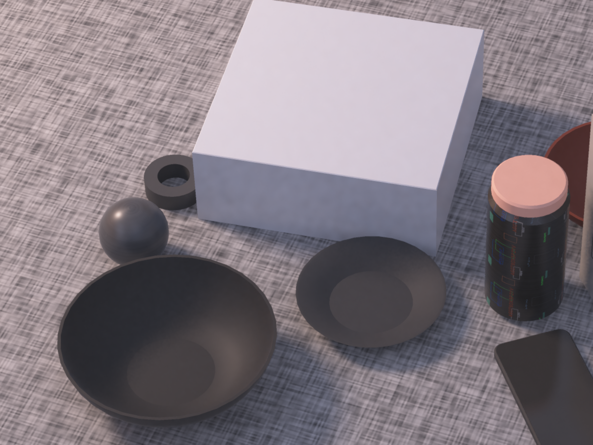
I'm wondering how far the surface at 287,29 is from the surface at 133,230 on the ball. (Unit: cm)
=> 28
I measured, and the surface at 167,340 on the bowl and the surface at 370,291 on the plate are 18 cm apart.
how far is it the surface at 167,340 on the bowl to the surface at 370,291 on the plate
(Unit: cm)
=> 18
